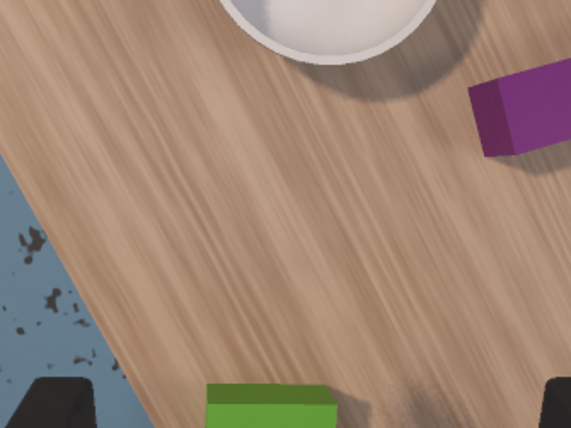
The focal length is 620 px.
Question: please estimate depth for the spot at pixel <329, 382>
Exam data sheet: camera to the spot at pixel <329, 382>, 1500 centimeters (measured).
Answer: Roughly 25.5 centimeters. The 1500 centimeters figure must have the wrong number or unit.

